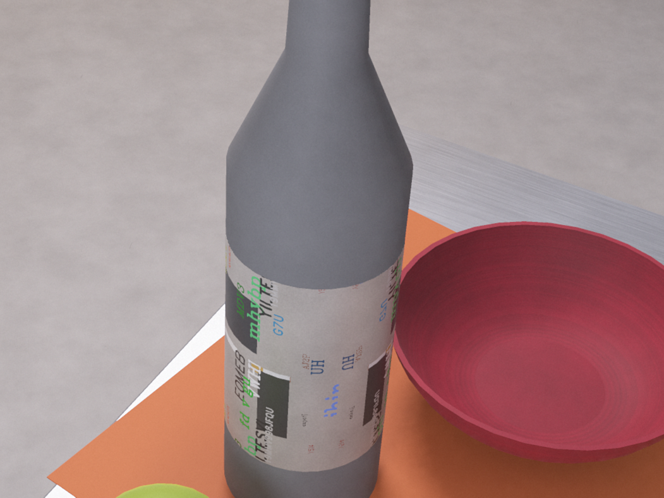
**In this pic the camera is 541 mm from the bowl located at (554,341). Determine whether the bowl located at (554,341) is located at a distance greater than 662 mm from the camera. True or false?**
false

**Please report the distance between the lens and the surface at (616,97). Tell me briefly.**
The surface at (616,97) has a depth from the camera of 1518 mm.

